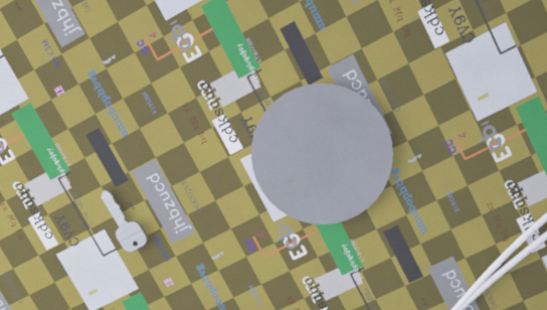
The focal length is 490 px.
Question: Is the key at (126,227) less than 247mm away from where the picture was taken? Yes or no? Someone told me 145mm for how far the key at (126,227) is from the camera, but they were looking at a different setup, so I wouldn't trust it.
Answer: no

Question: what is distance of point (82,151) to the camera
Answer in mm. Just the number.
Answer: 364

